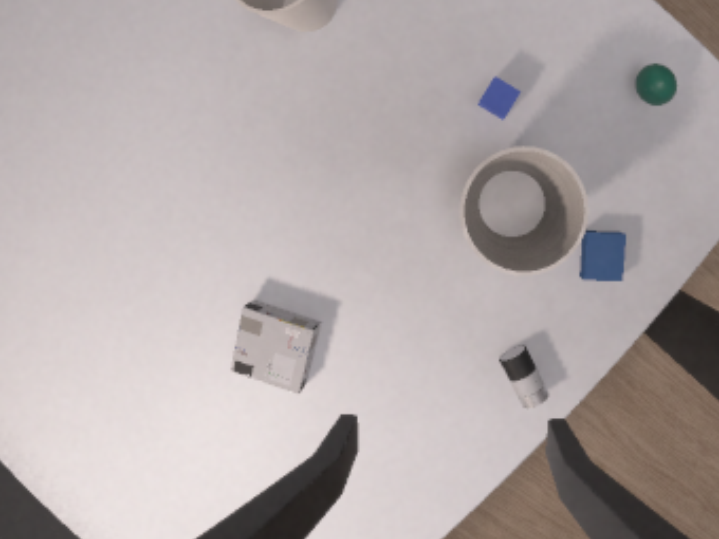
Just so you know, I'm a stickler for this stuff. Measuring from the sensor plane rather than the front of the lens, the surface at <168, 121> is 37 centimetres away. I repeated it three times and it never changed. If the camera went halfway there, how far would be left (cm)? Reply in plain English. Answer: That would be 18.5 centimetres.
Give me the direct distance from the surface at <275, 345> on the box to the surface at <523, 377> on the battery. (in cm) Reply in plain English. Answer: Straight line: 15.7 centimetres.
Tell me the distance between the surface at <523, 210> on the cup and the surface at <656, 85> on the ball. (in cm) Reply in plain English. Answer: I get 11.2 centimetres.
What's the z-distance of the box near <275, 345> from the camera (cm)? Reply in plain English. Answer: It's 35.9 centimetres away.
